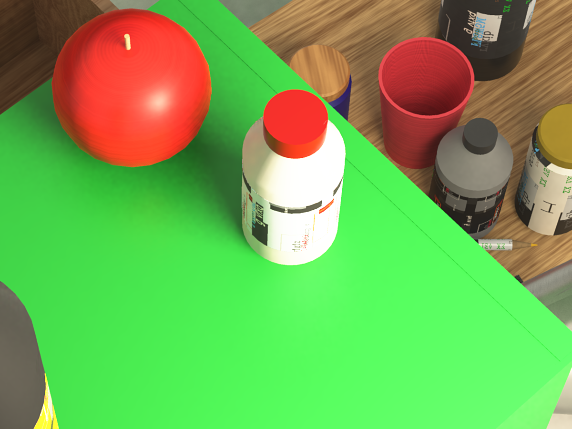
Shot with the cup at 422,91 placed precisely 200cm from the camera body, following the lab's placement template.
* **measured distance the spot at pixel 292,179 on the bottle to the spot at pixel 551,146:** 89.1cm
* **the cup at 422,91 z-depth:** 200cm
